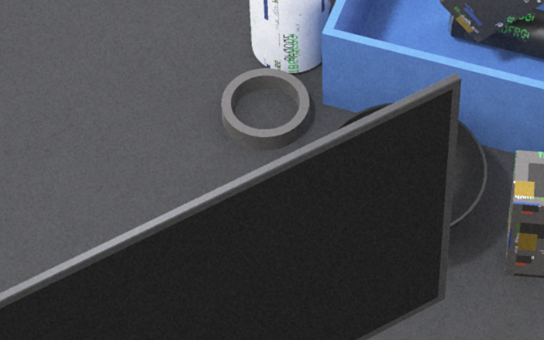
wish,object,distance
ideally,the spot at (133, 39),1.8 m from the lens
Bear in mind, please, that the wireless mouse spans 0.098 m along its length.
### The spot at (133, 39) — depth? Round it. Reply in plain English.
2.4 m from the camera.

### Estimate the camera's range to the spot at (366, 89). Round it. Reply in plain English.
About 2.2 m.

